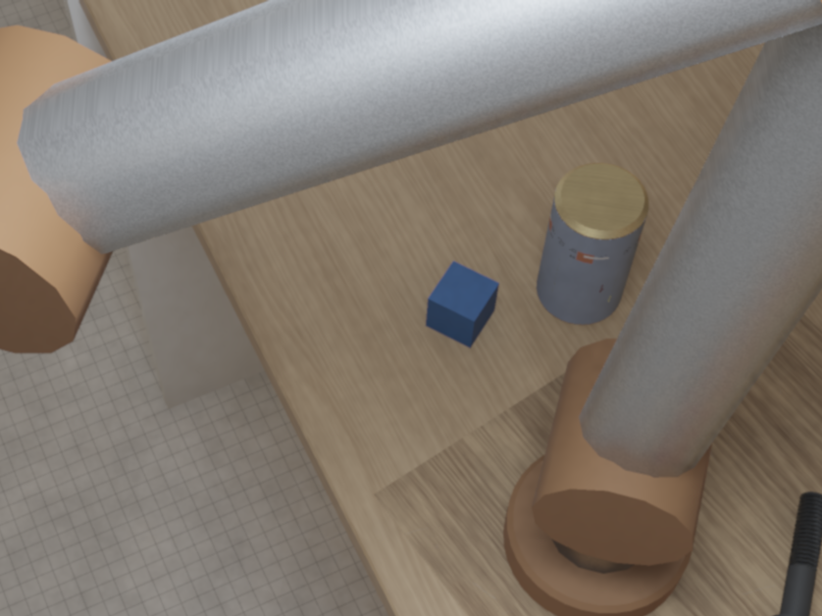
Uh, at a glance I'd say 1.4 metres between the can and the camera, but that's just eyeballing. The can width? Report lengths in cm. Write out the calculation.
Distance from the camera ~ 100.2 cm
Edges: (546, 234), (634, 253)
Span in the image = sqrt((634 - 546)**2 + (253 - 234)**2) = 90 px
Focal length ~ 1410 px
Physical span = distance from the camera * span in the image / focal length = 100.2 * 90 / 1410 = 6.4 cm
